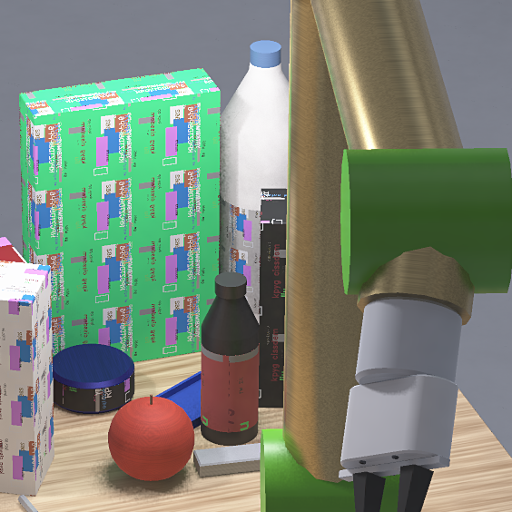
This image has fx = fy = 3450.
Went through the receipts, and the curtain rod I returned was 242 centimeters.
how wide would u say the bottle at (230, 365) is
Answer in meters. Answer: 0.05
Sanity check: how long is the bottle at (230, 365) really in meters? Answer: 0.17
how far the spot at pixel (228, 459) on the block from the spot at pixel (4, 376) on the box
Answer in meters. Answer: 0.24
